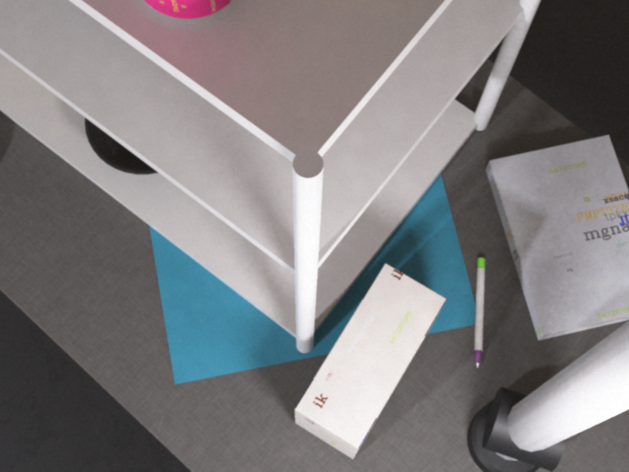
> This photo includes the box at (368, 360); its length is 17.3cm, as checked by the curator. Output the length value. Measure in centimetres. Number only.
17.3
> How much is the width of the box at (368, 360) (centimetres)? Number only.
6.6
